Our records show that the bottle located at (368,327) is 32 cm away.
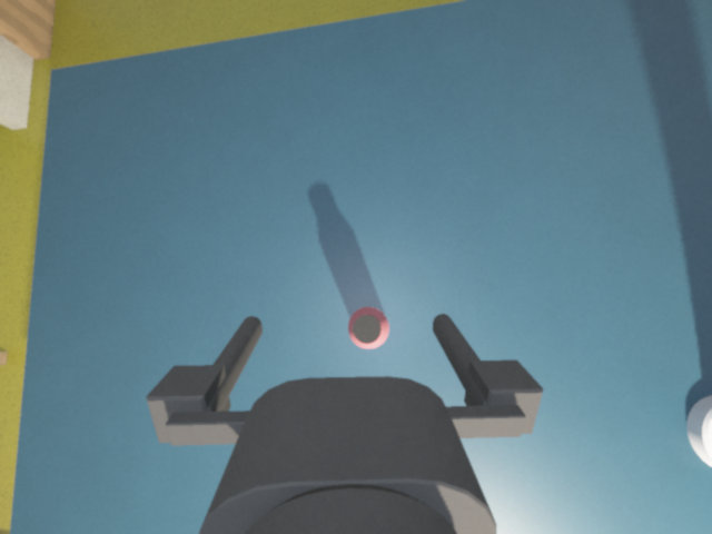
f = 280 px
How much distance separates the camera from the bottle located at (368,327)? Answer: 32 cm
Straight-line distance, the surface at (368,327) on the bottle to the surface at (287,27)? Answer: Roughly 159.6 cm
